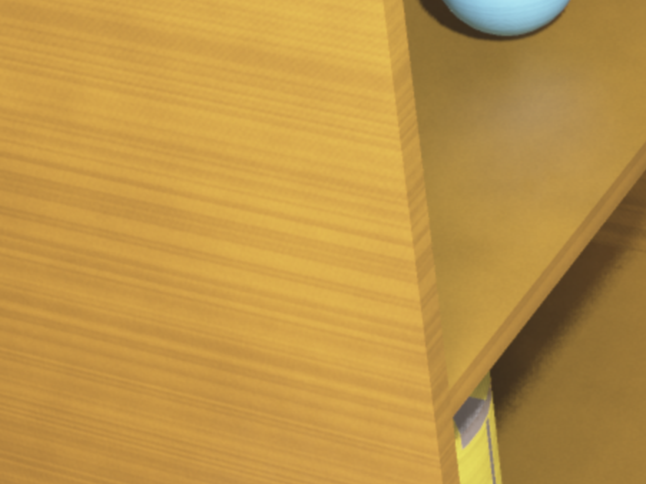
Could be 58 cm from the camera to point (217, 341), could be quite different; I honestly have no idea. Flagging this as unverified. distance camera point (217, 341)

Approx. 76.6 cm.

